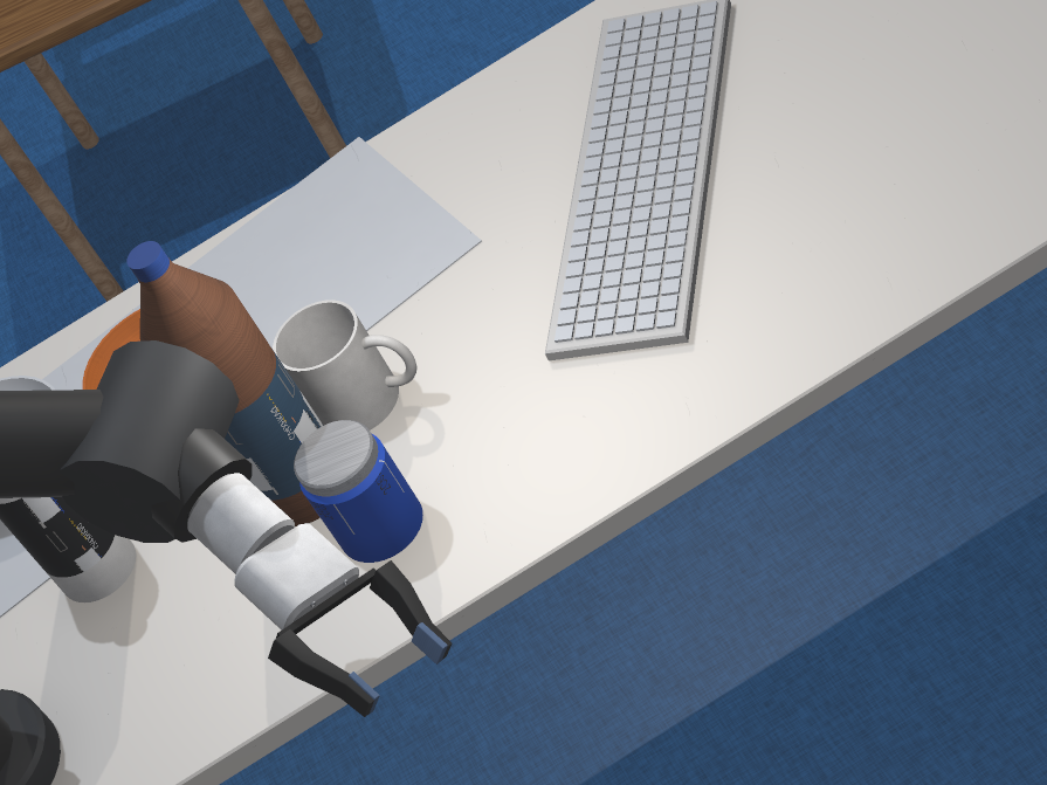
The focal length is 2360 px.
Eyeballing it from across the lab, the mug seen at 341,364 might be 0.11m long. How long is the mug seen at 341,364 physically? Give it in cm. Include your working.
Distance from the camera ≈ 211.8 cm
Opposite edges: (282, 326), (393, 406)
Span in the image = √((393 - 282)² + (406 - 326)²) = 137 px
True span = distance from the camera · span in the image / focal length = 211.8 · 137 / 2360 = 12.3 cm
